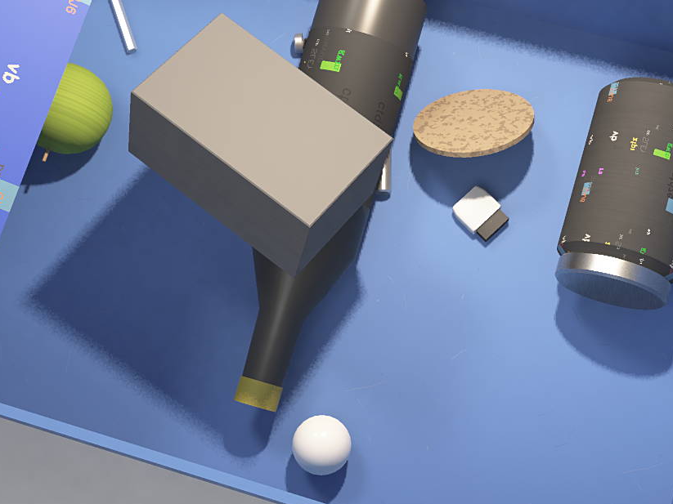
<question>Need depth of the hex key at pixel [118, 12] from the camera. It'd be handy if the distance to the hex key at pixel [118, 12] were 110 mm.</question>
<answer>Depth: 951 mm.</answer>
